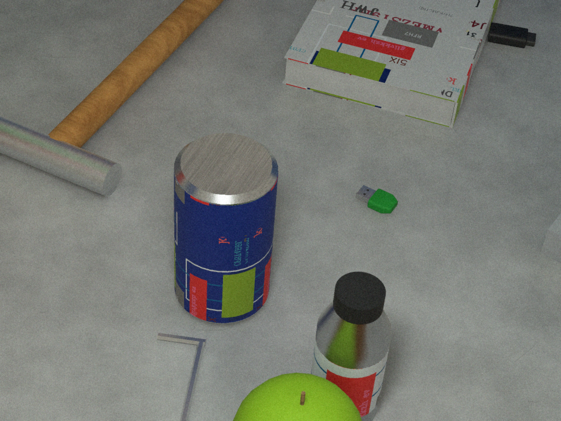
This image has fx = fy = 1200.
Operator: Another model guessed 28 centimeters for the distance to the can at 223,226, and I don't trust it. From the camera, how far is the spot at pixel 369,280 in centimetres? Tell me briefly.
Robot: Close to 70.6 centimeters.
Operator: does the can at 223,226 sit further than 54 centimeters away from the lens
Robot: yes
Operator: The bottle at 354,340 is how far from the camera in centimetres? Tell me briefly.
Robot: 70.3 centimeters, roughly.
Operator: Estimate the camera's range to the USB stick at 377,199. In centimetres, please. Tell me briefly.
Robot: I'd say 90.4 centimeters.
